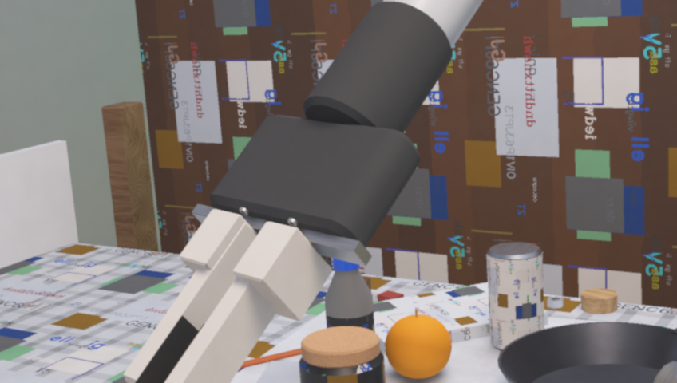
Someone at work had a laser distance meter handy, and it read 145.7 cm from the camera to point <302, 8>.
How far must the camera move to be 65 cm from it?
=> 80.7 cm
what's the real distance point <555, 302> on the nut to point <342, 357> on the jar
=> 43.7 cm
